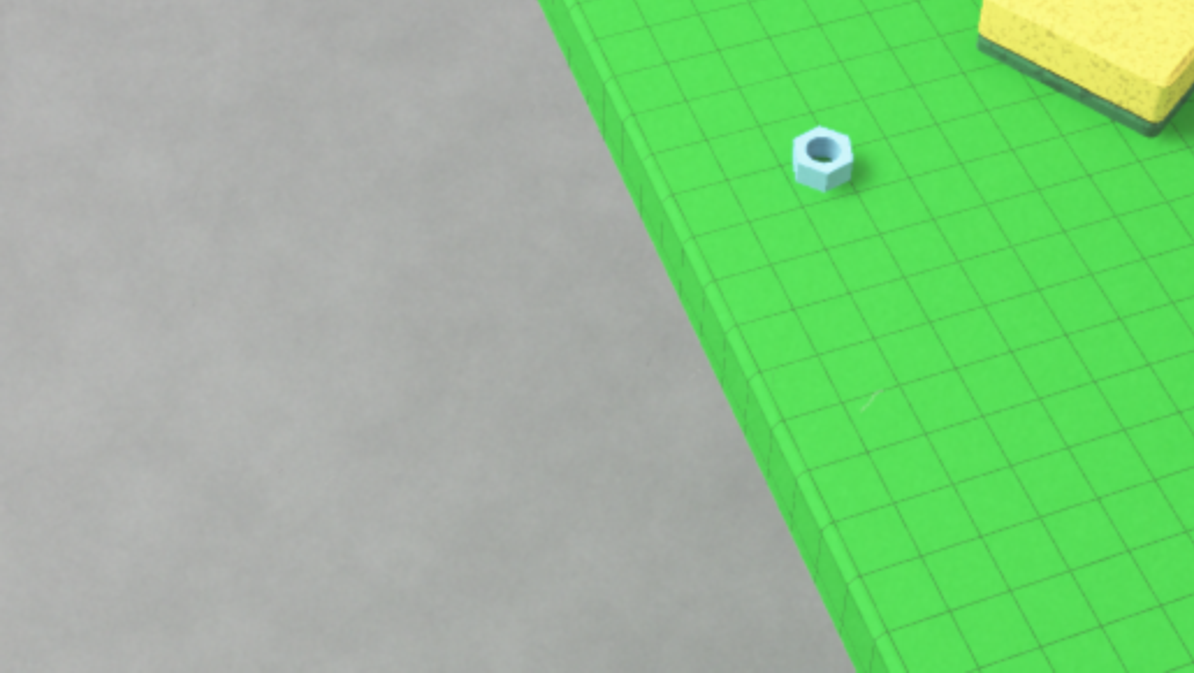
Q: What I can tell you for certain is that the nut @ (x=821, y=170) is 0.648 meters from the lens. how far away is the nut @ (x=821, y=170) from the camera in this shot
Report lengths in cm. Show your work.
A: Distance from the camera ≈ 64.8 cm (given)
No estimate is needed, so the answer is 64.8 cm.
